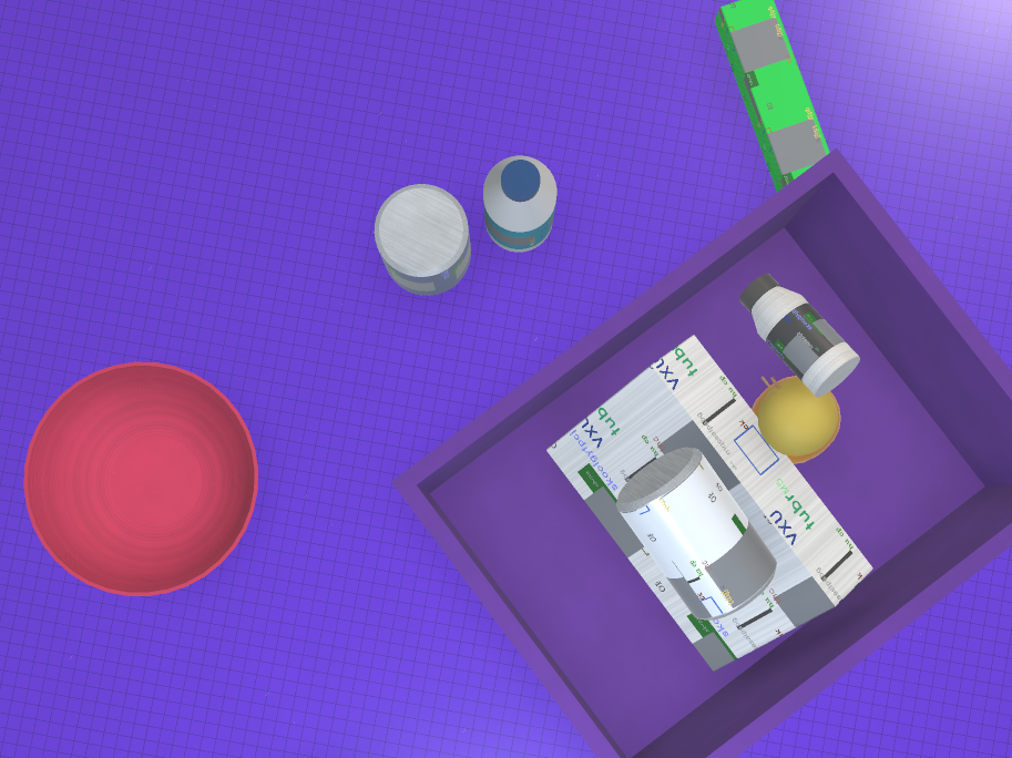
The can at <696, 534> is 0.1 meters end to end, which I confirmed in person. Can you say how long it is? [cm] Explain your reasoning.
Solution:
Real size ≈ 10.0 cm (from the question)
So the length is 10.0 cm.
